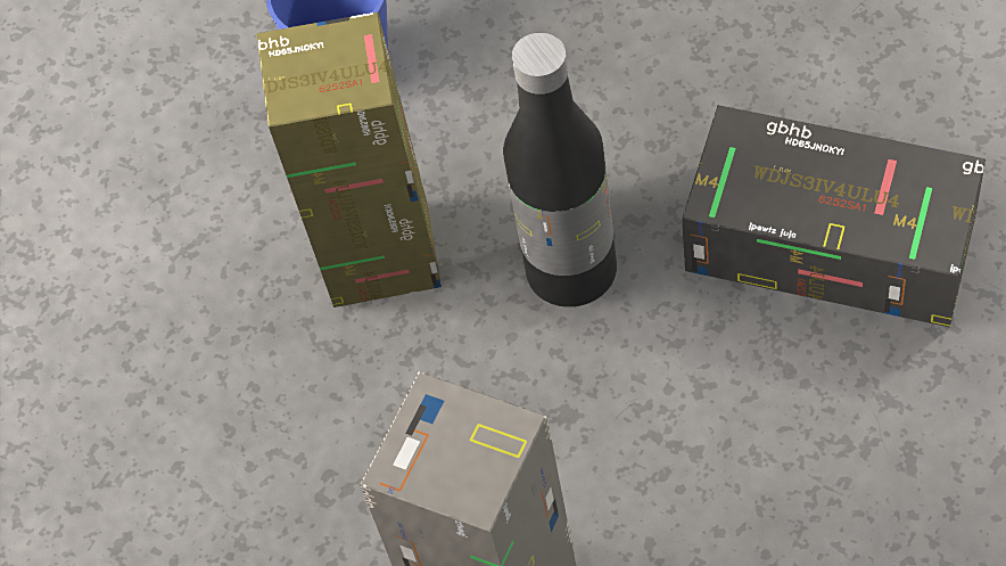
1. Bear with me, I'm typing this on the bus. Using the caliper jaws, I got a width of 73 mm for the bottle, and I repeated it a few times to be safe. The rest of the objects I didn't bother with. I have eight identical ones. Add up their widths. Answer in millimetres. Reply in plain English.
It works out to 584 mm.
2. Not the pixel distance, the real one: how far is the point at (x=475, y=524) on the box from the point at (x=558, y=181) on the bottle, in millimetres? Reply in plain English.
It comes to 335 mm.
